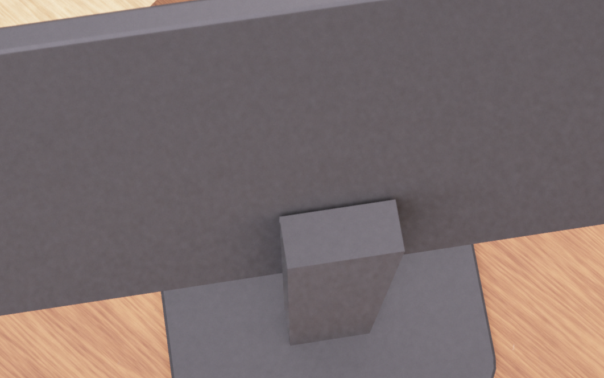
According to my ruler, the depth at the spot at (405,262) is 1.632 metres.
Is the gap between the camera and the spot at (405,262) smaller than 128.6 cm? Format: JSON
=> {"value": false}
